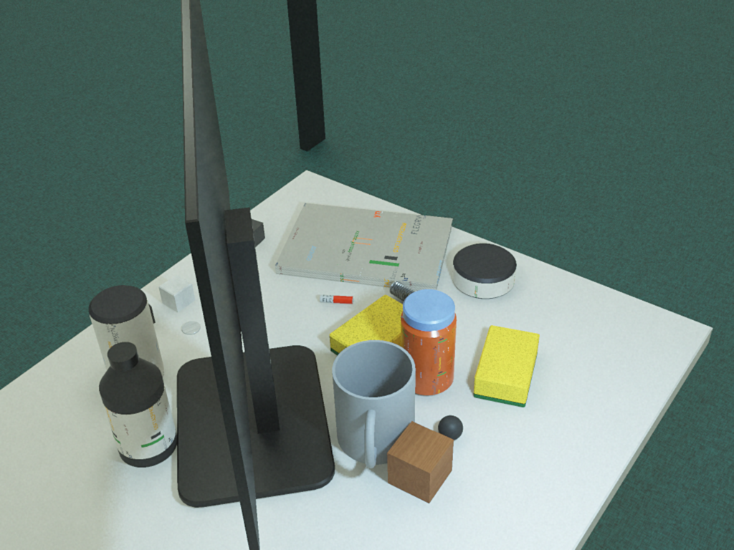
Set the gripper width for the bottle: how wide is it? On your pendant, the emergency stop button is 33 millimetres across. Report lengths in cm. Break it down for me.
Distance from the camera ≈ 93.9 cm
Endpoints: (106, 413), (166, 395)
Apparent size = √((166 - 106)² + (413 - 395)²) = 63 px
Focal length ≈ 890 px
True size = distance from the camera · apparent size / focal length = 93.9 · 63 / 890 = 6.6 cm
